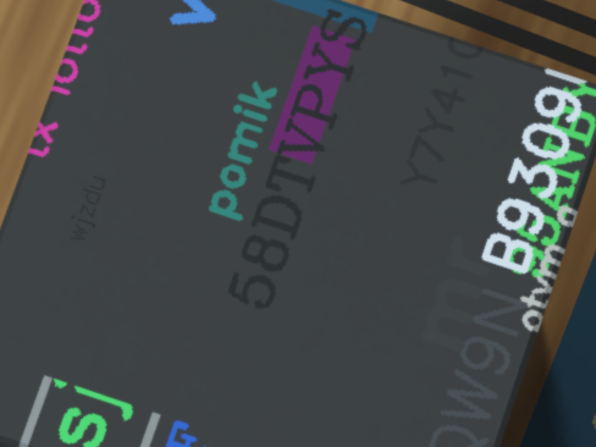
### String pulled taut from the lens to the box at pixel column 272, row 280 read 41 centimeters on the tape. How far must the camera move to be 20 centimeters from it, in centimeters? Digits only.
21

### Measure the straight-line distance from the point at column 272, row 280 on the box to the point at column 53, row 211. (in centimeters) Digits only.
3.4

